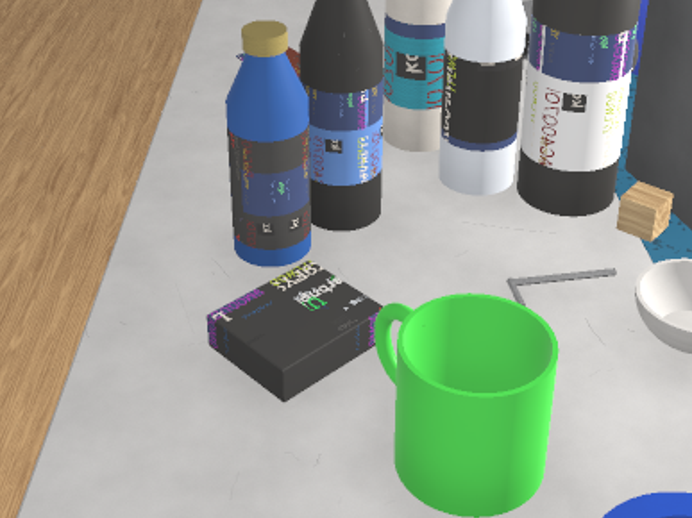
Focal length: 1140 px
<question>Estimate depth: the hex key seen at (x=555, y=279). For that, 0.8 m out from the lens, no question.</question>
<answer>The depth is 0.8 m.</answer>
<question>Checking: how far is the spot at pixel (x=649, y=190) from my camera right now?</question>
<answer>0.85 m.</answer>
